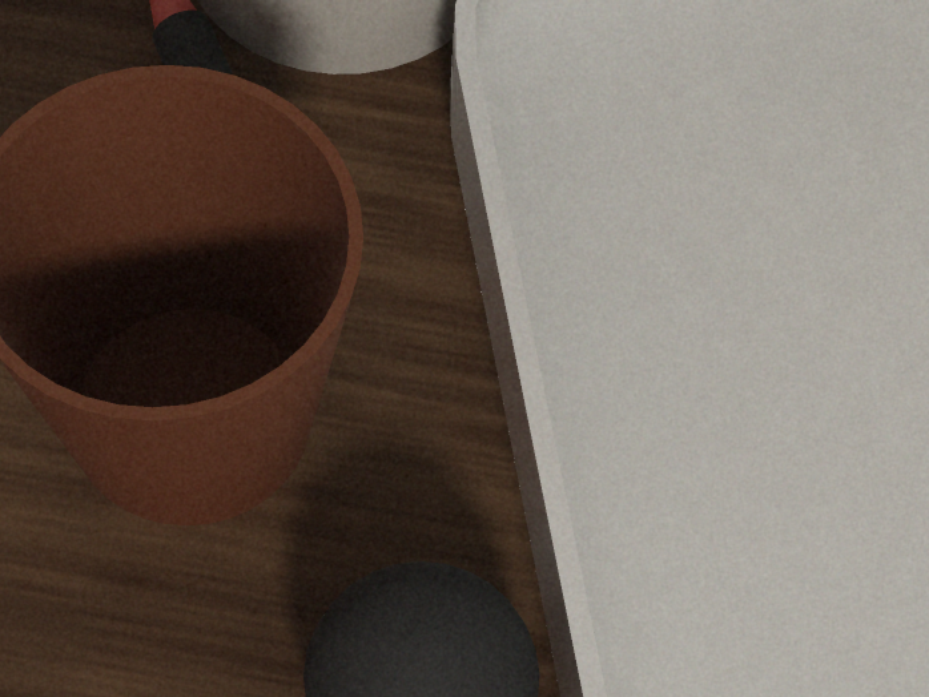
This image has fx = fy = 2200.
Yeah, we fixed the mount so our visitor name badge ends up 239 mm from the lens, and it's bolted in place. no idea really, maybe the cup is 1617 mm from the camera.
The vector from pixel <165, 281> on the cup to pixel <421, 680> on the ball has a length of 134 mm.
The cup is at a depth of 537 mm.
